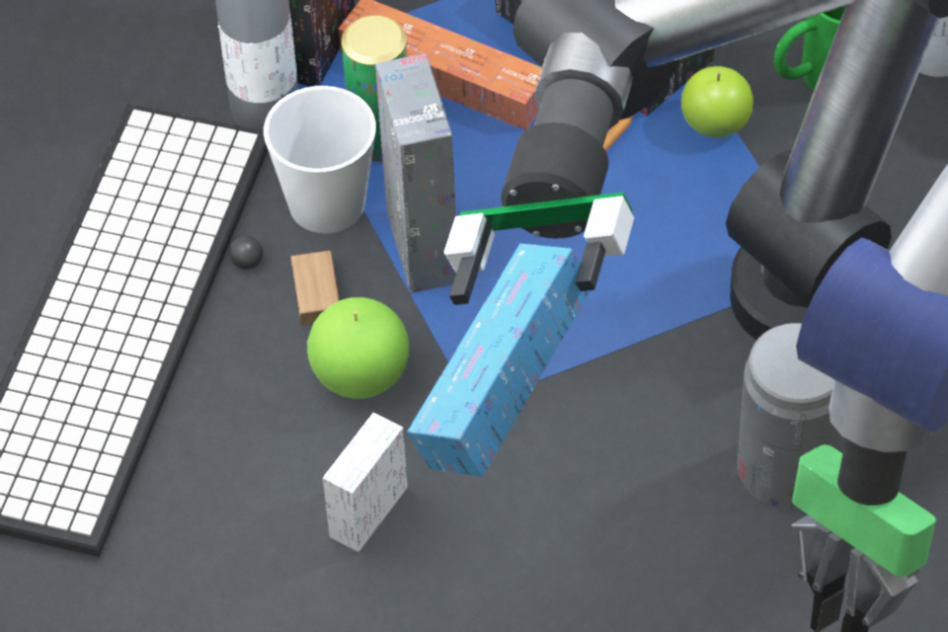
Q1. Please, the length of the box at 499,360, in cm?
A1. 18 centimetres

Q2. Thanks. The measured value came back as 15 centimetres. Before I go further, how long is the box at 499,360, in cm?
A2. 15 centimetres

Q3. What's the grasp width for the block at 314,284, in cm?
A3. 3 centimetres

